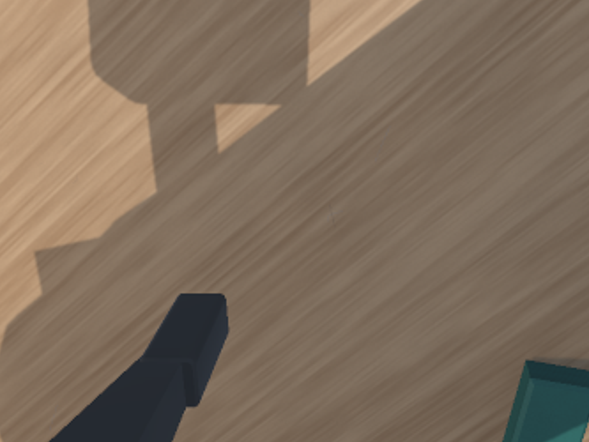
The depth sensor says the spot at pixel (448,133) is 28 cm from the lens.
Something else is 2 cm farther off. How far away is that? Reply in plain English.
That comes to 30 cm.

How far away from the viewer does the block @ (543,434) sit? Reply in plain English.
It's 30.4 cm away.

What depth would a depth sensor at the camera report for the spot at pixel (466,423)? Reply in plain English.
Depth: 33 cm.

